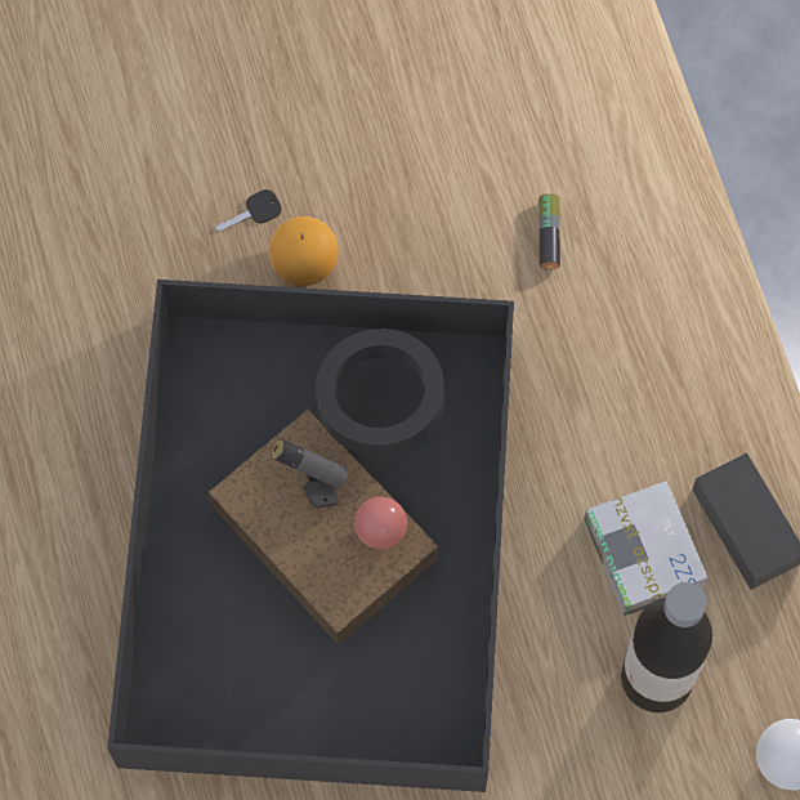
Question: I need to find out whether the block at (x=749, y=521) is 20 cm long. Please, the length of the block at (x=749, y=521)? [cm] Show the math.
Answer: Distance ≈ 215.6 cm
Opposite edges: (718, 468), (780, 575)
Size in the image = √((780 − 718)² + (575 − 468)²) = 124 px
Focal length ≈ 2600 px
Physical size = distance × size in the image / focal length = 215.6 × 124 / 2600 = 10.3 cm
